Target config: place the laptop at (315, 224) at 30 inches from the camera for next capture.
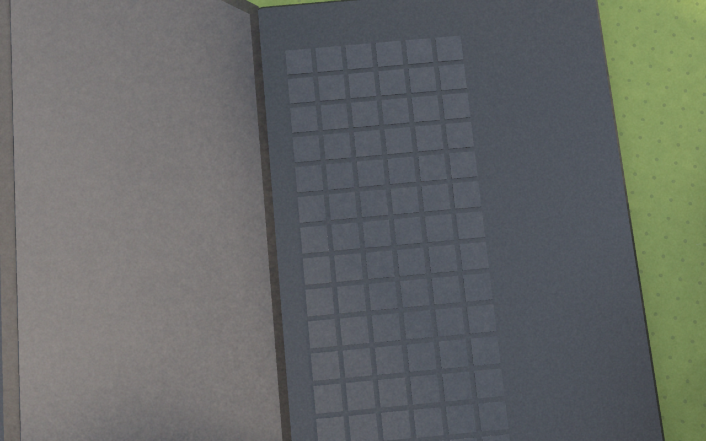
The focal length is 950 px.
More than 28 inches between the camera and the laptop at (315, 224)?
No.
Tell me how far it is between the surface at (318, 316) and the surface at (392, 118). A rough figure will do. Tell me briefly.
As the crow flies, the surface at (318, 316) to the surface at (392, 118) is 5 inches.
